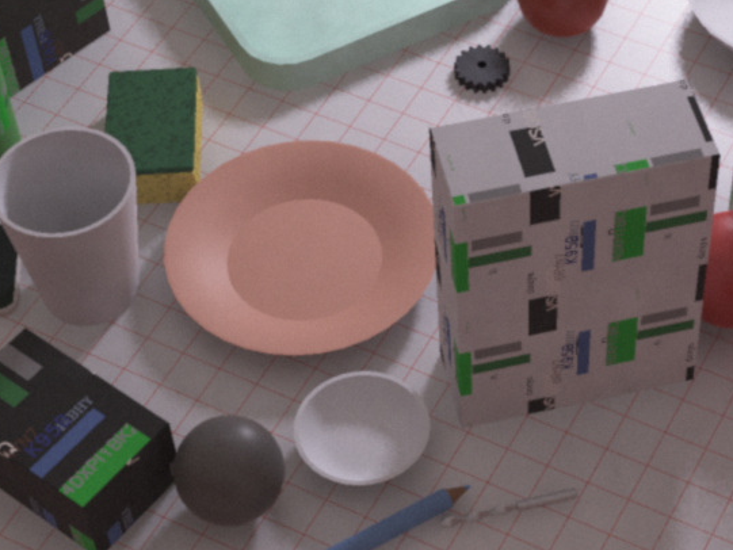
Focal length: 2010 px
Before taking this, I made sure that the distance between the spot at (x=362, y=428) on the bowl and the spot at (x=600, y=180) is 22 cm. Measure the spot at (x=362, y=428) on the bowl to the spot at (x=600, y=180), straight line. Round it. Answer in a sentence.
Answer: In the real scene, the spot at (x=362, y=428) on the bowl and the spot at (x=600, y=180) are separated by 22 cm, point to point.
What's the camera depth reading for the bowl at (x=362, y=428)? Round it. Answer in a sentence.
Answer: Relative to the camera, the bowl at (x=362, y=428) sits at a depth of 109 cm.
